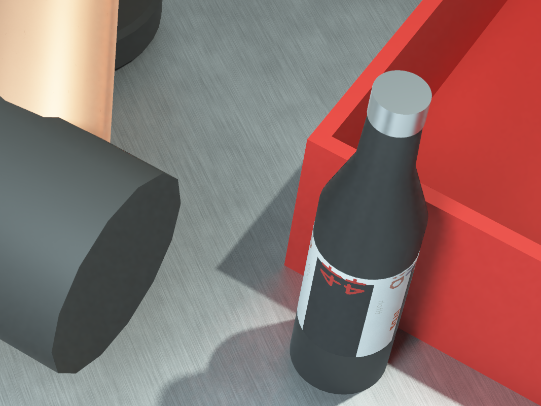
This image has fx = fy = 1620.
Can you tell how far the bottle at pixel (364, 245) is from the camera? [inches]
Looks like 33.6 inches.
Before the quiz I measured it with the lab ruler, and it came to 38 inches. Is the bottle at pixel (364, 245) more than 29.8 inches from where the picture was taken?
yes
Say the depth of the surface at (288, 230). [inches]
46.1 inches from the camera.
